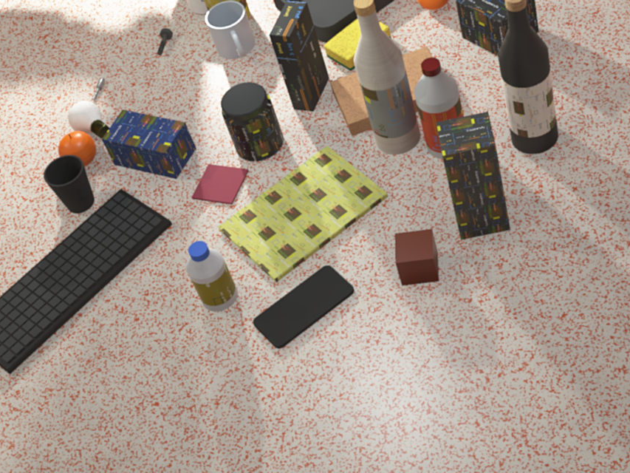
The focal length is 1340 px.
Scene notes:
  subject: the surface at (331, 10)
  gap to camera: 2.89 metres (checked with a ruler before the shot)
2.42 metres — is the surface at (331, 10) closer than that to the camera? no
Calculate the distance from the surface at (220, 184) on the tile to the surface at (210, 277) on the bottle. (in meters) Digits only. 0.32
